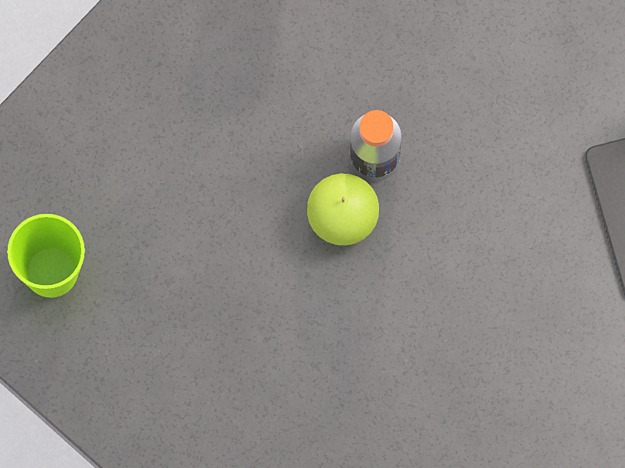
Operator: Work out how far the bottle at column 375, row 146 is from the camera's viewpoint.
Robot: Approximately 12.4 ft.
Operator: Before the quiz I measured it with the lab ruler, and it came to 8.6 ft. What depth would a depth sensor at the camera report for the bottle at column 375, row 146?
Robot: 8.6 ft.
